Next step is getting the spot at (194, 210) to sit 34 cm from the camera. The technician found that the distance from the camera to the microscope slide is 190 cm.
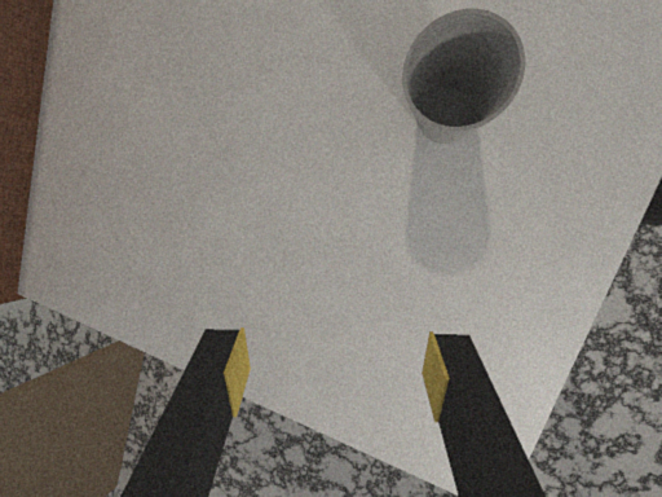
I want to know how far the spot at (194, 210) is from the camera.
Approximately 41.5 cm

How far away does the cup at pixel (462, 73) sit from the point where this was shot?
Approximately 29.5 cm

